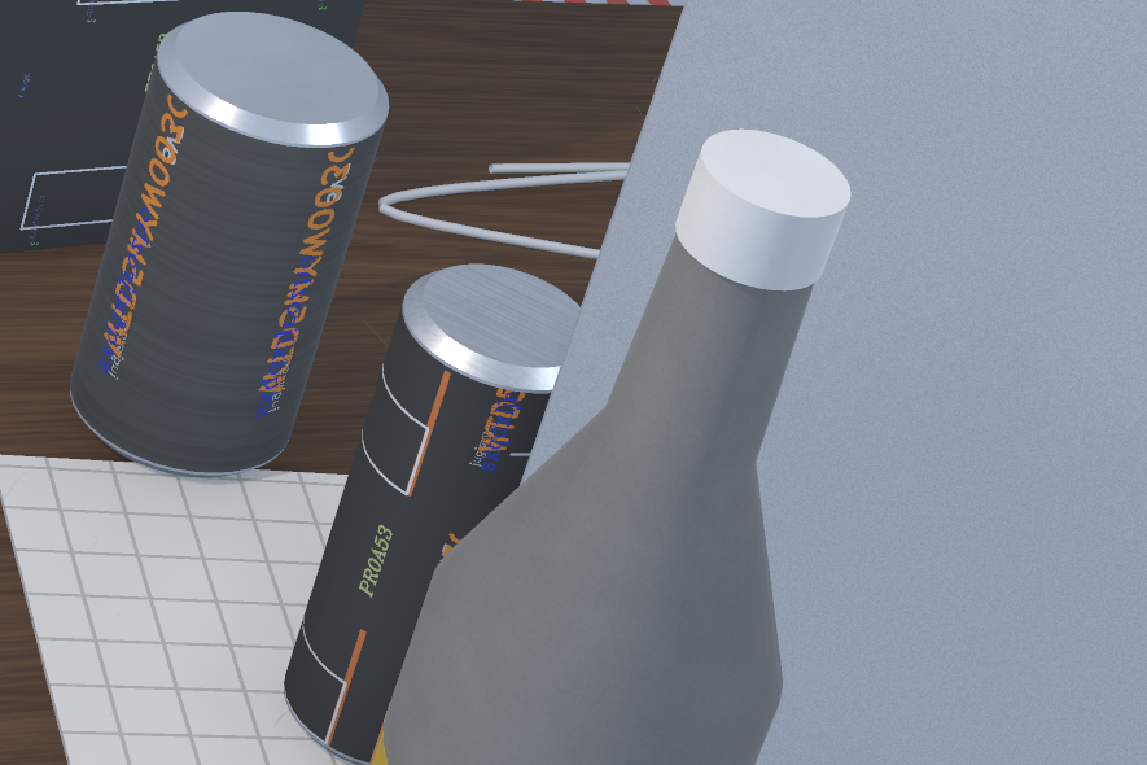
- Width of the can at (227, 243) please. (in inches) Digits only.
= 2.5
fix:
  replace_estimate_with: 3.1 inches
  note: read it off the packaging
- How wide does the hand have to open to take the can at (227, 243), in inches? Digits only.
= 3.1
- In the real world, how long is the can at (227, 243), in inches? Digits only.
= 6.4
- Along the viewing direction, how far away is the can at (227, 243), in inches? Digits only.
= 51.6
